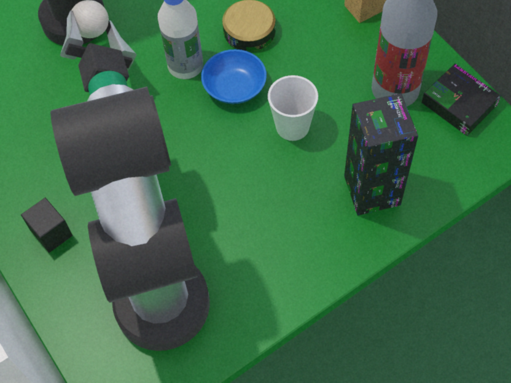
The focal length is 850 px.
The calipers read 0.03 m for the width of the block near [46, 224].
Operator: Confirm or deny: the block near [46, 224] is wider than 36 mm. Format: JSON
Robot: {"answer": false}
